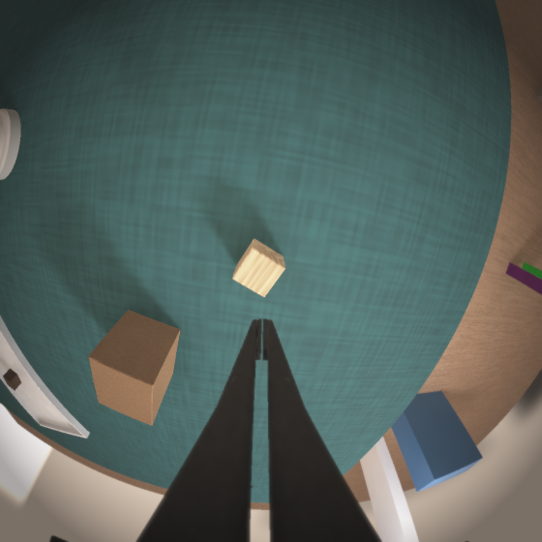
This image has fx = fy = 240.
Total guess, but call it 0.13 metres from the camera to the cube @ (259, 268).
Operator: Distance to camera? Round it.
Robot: About 0.17 metres.
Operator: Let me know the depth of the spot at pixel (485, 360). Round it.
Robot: About 1.39 metres.
